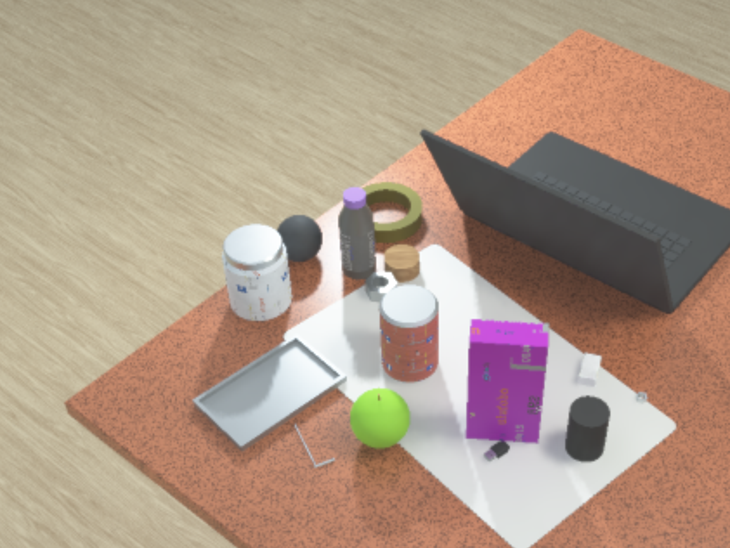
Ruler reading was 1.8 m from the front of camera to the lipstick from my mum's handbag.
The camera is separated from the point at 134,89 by 3.35 m.
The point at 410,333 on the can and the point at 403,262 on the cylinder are 0.21 m apart.
